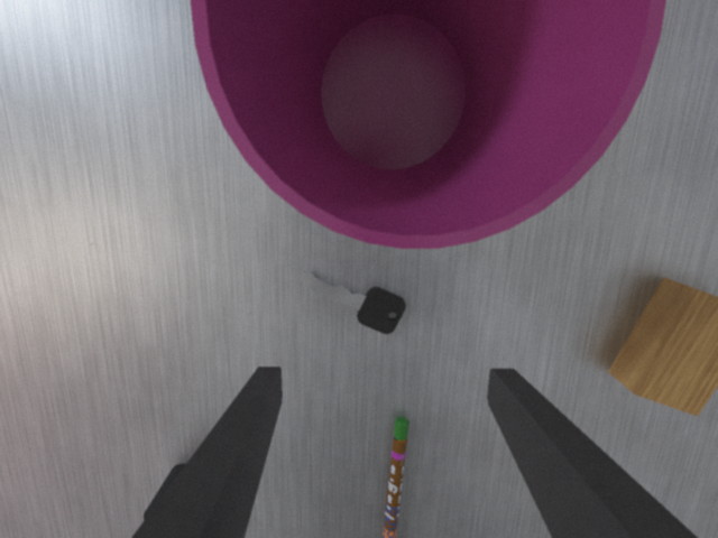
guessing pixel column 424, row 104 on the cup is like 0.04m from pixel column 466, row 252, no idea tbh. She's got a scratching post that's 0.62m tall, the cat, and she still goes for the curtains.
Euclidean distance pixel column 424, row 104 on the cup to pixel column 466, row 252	0.066m
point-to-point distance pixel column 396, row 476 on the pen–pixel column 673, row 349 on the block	0.14m
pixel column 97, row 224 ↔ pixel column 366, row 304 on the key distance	0.126m
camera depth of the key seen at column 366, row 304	0.181m
